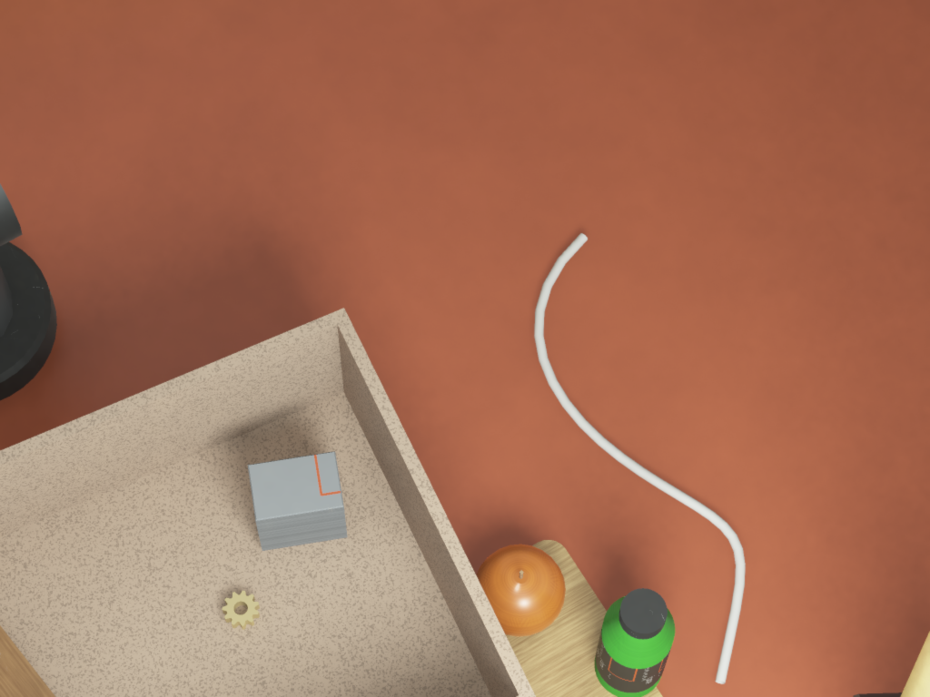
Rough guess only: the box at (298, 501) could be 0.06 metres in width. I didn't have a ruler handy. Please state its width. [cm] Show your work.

Distance ~ 151.2 cm
Edges: (253, 508), (341, 494)
Size in pixels = sqrt((341 - 253)**2 + (508 - 494)**2) = 89 px
Focal length ~ 2240 px
True size = distance * size in pixels / focal length = 151.2 * 89 / 2240 = 6.0 cm
